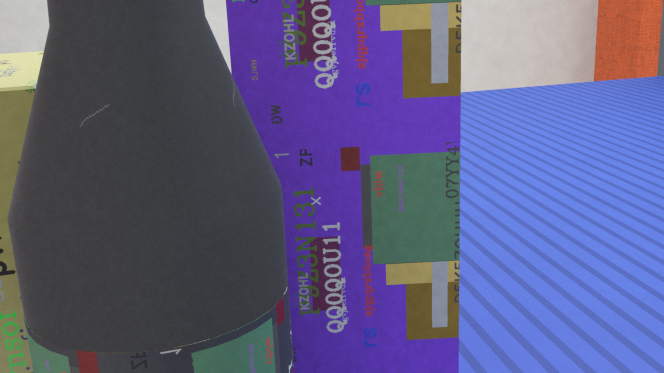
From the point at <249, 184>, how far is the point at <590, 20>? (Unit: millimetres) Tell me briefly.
Around 2862 mm, point to point.
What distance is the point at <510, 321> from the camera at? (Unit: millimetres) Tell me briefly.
About 400 mm from the camera.
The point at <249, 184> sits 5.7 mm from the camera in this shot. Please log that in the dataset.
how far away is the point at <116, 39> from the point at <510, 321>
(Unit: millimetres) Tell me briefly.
approx 306 mm
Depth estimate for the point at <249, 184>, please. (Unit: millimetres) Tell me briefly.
About 156 mm, going by the photo. Is 5.7 mm a typo?
